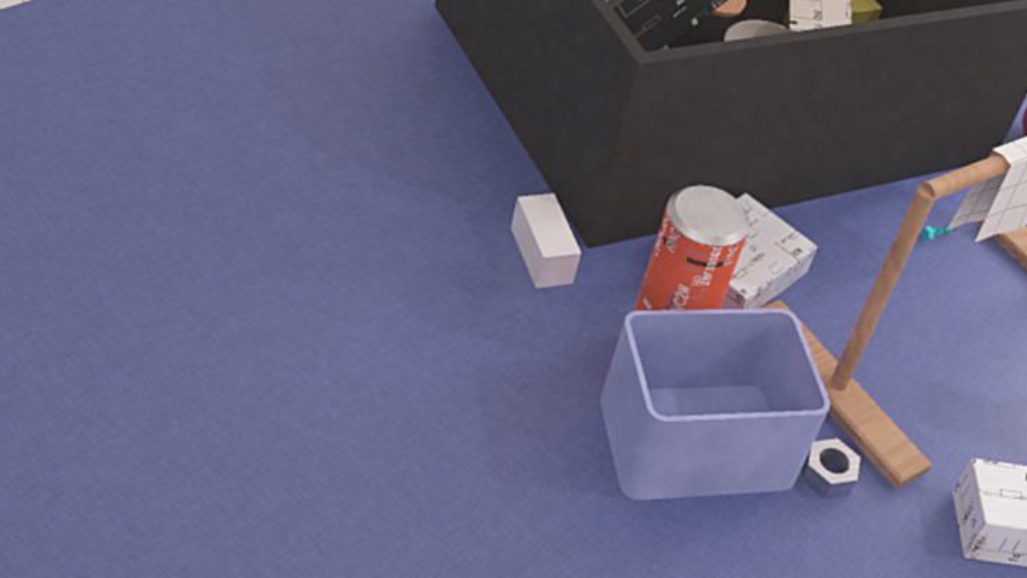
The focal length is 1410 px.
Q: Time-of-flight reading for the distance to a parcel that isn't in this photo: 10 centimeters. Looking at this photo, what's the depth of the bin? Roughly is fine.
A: ~93 centimeters.
